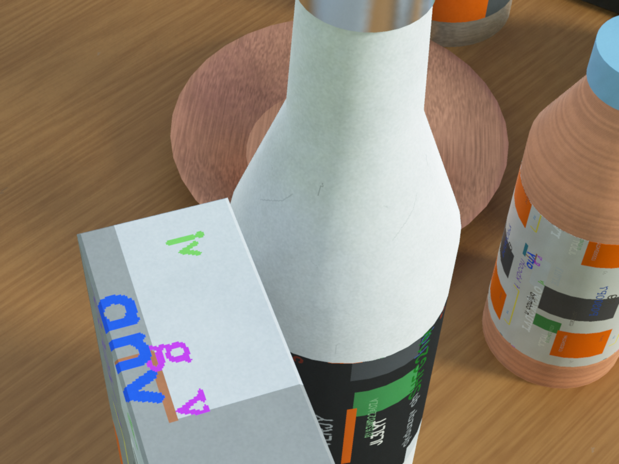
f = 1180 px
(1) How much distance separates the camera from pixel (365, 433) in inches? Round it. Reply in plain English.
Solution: The camera is separated from pixel (365, 433) by 13 in.
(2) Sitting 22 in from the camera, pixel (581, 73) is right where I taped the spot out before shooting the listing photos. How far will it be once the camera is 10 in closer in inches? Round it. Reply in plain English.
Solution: Going by the figure you gave, it's 12 in.
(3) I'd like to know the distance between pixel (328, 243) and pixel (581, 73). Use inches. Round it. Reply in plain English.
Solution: Pixel (328, 243) and pixel (581, 73) are 12 in apart.
